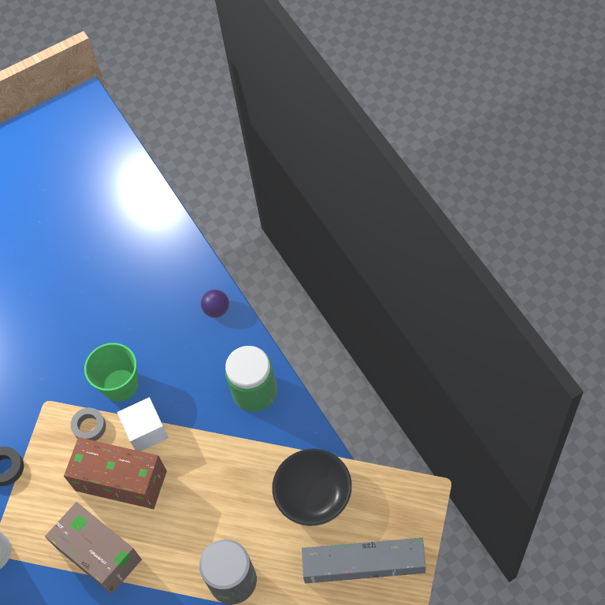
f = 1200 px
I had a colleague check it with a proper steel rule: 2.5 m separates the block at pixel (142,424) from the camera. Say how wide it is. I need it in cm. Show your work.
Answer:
Depth ≈ 250.0 cm (as stated)
Edges: (126, 432), (158, 418)
Apparent span = √((158 − 126)² + (432 − 418)²) = 35 px
True span = depth × apparent span ÷ focal length = 250.0 × 35 ÷ 1200 = 7.3 cm
